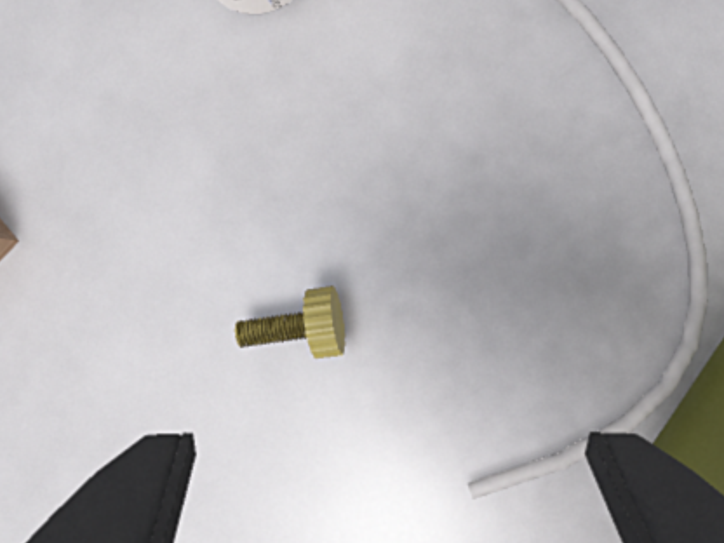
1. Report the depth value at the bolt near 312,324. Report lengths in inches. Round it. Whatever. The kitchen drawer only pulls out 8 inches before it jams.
It's about 10 inches away.
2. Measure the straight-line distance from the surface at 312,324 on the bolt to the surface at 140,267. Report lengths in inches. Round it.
Close to 4 inches.
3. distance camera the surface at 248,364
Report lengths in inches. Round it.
Maybe 11 inches.
